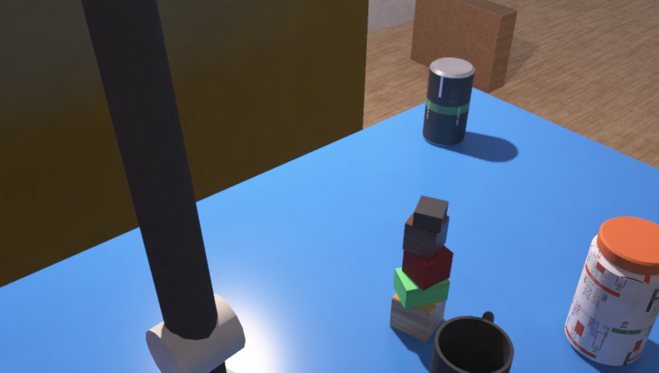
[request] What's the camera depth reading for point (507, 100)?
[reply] roughly 3041 millimeters
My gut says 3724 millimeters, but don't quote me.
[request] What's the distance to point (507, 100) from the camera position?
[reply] roughly 3041 millimeters
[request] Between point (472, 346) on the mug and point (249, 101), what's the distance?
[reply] roughly 740 millimeters
